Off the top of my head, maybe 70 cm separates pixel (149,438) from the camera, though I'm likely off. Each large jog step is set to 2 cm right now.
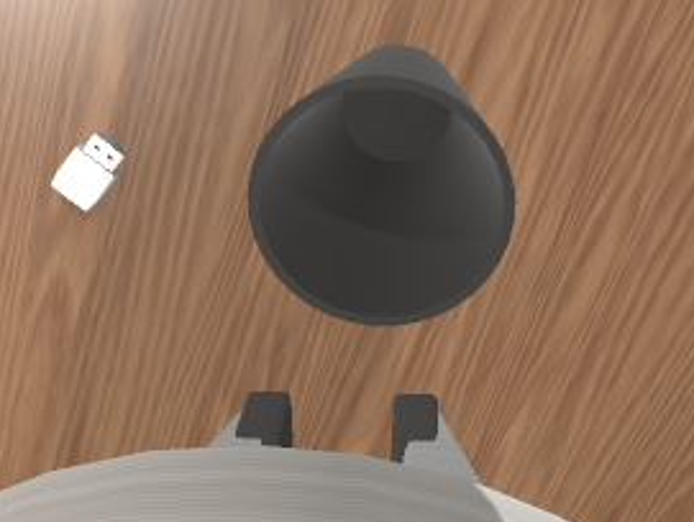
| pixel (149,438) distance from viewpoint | 38 cm |
